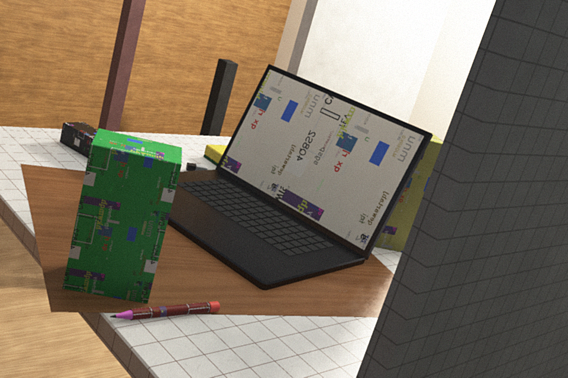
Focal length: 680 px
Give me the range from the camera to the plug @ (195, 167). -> Roughly 1234 mm.
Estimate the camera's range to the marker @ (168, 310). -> Roughly 751 mm.
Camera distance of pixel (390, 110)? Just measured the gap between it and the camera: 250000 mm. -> 250000 mm can't be right. It looks like about 2942 mm.
